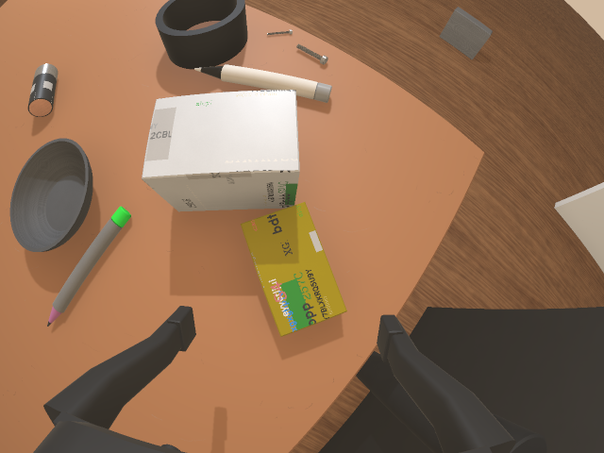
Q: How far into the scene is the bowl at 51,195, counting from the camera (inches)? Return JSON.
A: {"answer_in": 8.5}
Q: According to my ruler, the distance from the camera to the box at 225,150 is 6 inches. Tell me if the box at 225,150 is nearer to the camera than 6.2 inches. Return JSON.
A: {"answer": true}
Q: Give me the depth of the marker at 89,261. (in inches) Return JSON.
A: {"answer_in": 7.4}
